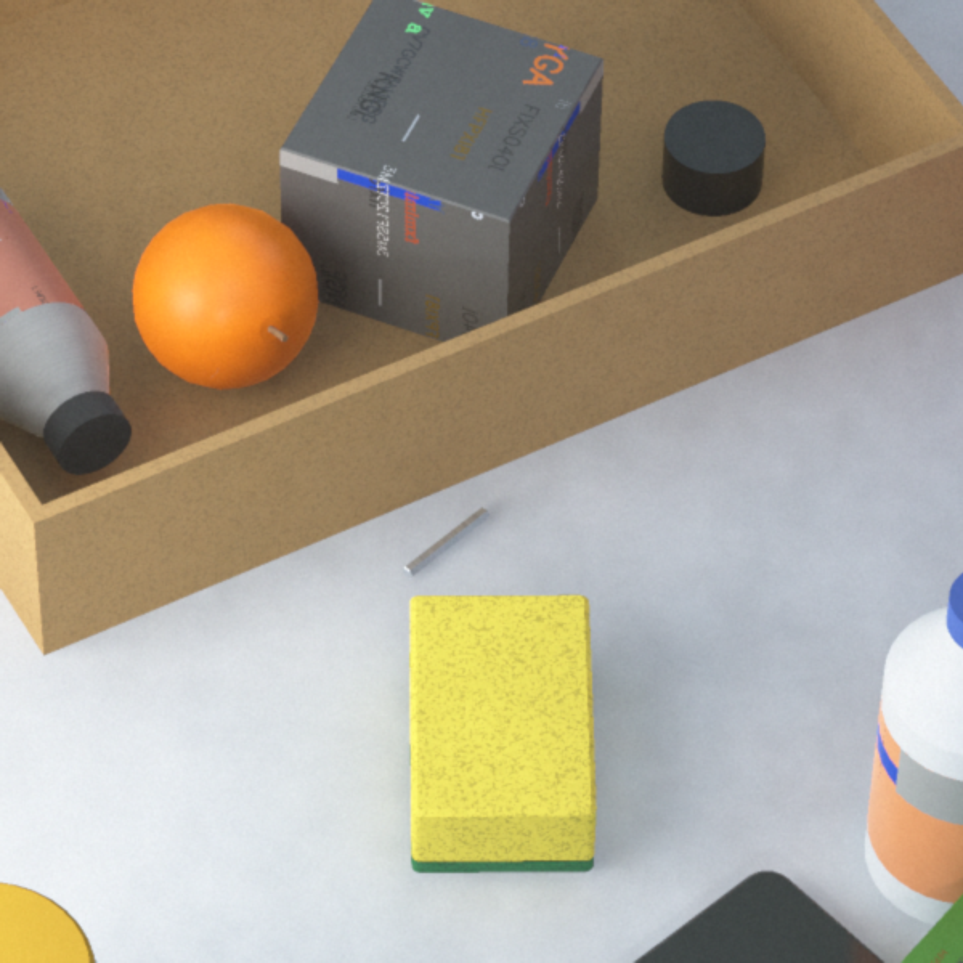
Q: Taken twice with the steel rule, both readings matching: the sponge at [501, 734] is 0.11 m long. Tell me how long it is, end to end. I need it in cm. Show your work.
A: Actual size = 11.0 cm (given)
So the length is 11.0 cm.
